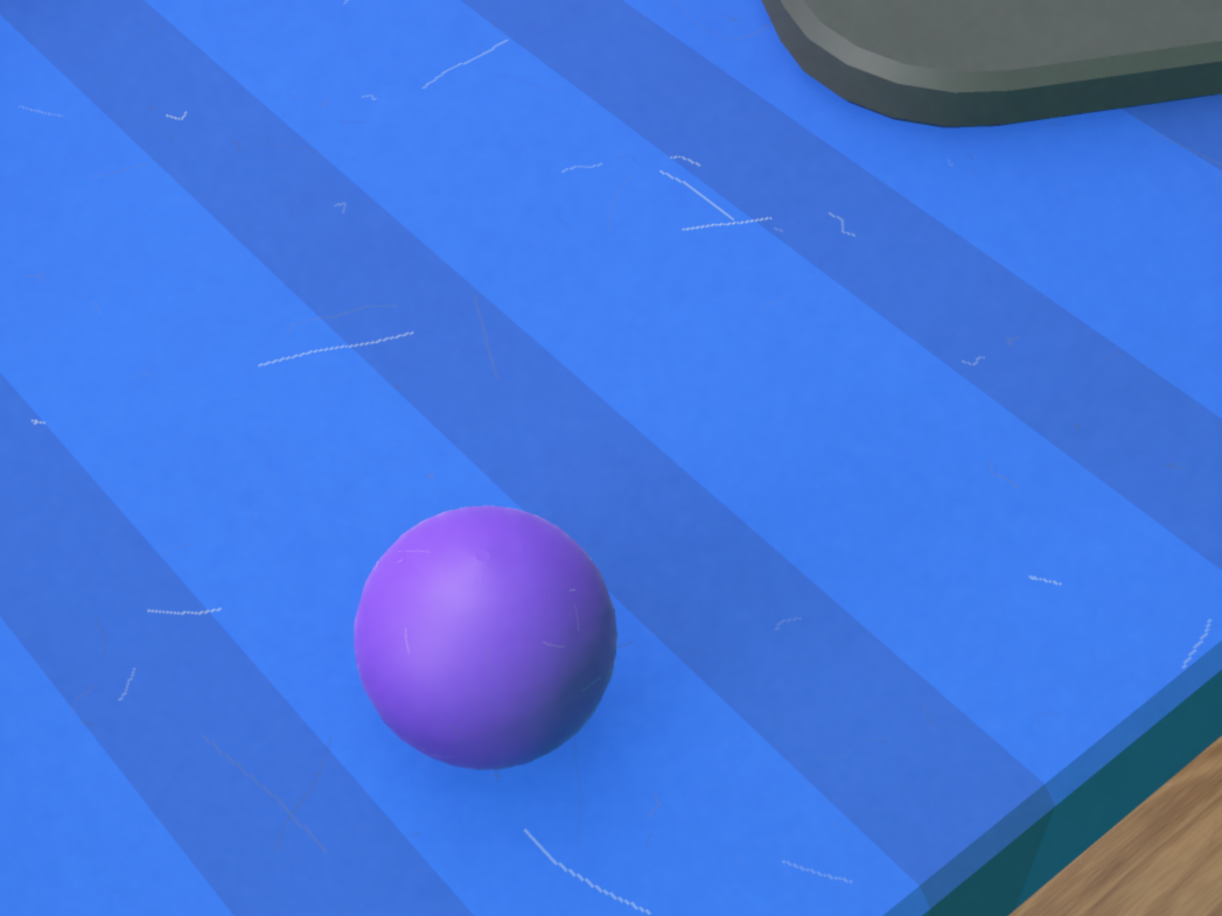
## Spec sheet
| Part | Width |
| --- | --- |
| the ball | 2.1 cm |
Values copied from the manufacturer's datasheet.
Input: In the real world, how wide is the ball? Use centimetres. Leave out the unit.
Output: 2.1
